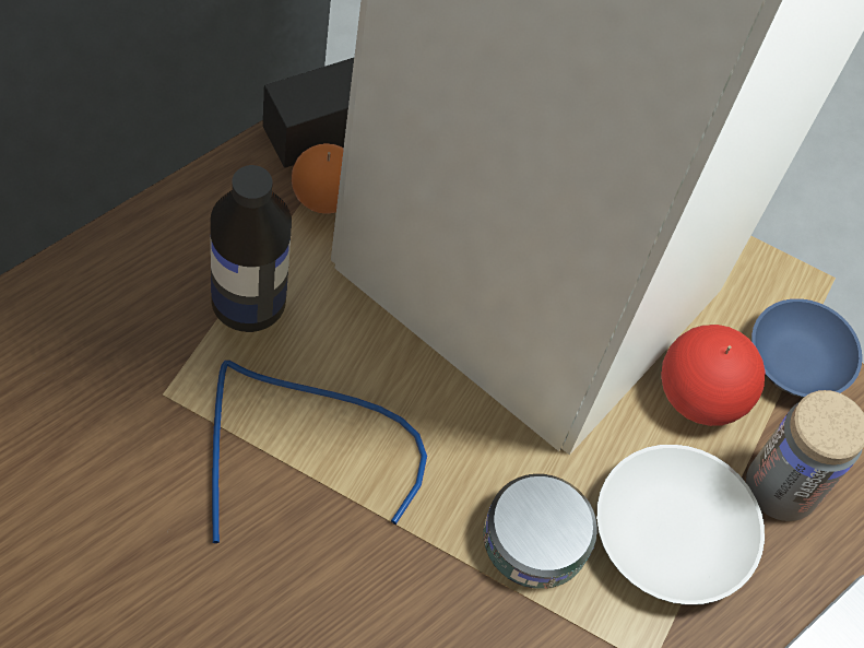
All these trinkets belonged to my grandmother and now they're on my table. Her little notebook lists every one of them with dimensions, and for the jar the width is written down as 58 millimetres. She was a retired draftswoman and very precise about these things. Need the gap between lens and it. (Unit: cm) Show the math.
True span = 5.8 cm, as given
Endpoints: (777, 430), (837, 481)
Span in pixels = sqrt((837 - 777)^2 + (481 - 430)^2) = 79 px
Focal length ≈ 1550 px
Distance from the camera = focal length * true span / span in pixels = 1550 * 5.8 / 79 = 113.8 cm
